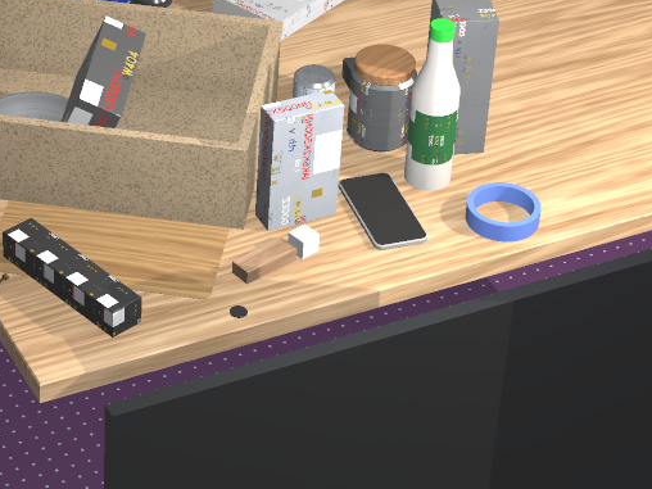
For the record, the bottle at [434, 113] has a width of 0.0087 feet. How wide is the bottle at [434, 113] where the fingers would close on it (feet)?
Roughly 0.2 feet. The 0.0087 feet figure must have the wrong number or unit.

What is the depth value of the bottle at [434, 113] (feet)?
10.1 feet

